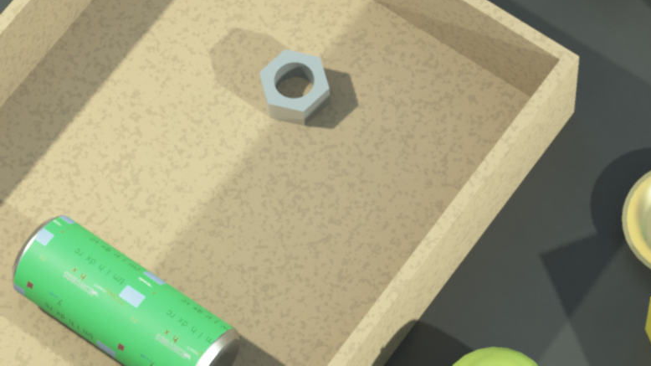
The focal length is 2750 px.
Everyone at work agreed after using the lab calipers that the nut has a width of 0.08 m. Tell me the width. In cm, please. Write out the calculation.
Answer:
Actual span ≈ 8.0 cm (as stated)
Answer: 8.0 cm
